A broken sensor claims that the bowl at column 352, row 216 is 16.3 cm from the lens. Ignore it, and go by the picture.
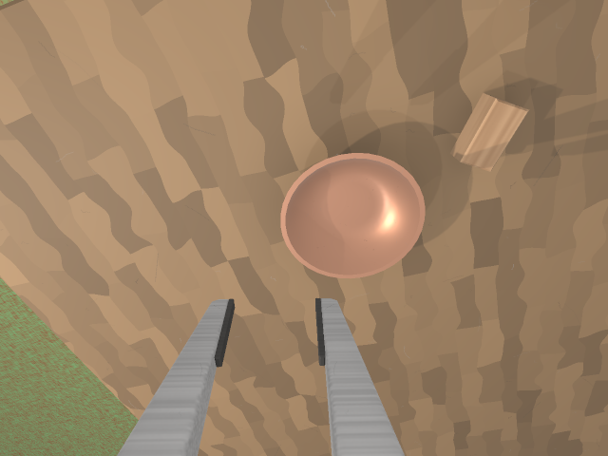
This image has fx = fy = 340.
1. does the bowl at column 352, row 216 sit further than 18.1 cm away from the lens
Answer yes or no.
yes
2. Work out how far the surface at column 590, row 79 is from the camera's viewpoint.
18.5 cm
